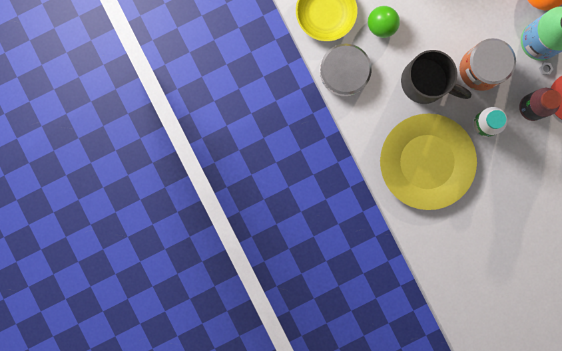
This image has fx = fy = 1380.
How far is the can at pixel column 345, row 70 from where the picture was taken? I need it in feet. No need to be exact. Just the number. 8
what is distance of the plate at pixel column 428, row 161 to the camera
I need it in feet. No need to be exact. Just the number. 8
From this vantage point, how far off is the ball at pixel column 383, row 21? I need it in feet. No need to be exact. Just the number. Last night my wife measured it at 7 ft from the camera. 7
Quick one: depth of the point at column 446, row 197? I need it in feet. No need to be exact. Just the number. 7
